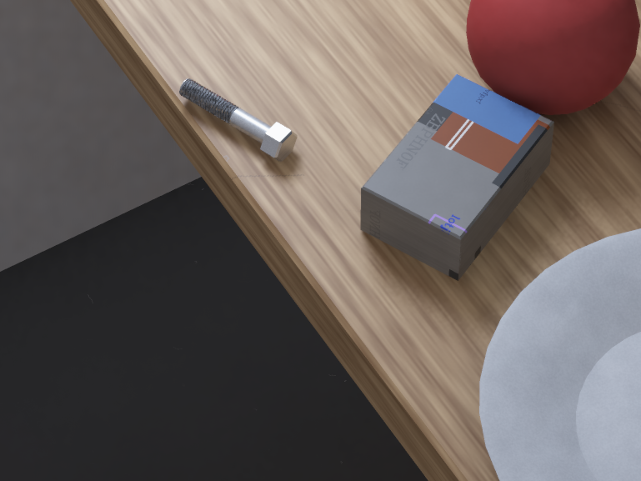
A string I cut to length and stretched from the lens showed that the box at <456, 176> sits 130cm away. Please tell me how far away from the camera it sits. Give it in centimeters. Depth: 130cm.
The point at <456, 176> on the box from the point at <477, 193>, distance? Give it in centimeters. I get 1.6cm.
